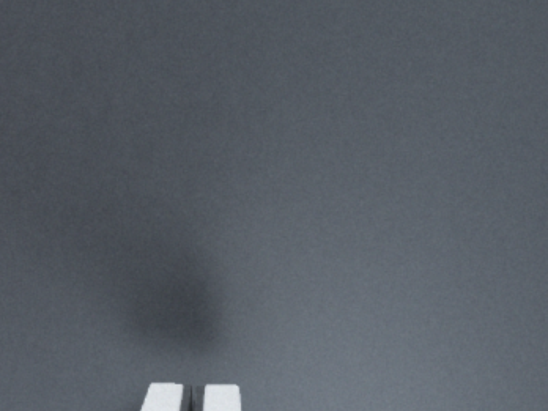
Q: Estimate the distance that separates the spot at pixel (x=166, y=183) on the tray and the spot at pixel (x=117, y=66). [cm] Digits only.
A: 2.7
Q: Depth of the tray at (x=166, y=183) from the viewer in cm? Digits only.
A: 14.4
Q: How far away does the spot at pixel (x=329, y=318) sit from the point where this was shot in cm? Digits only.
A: 15.7
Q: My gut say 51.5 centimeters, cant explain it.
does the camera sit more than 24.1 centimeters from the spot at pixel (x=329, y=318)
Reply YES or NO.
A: NO.
